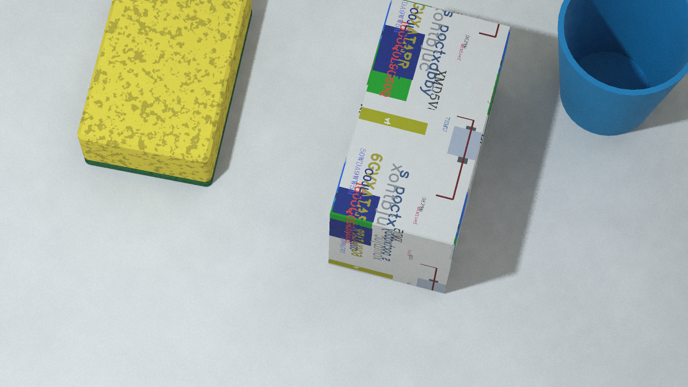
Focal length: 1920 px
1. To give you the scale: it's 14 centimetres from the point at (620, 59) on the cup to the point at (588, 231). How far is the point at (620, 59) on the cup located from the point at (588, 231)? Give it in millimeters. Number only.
140
